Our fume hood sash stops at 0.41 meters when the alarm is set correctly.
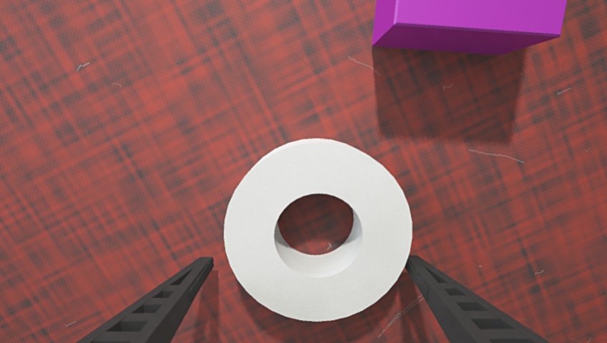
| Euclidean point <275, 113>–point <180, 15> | 0.05 meters |
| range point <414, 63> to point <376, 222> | 0.063 meters |
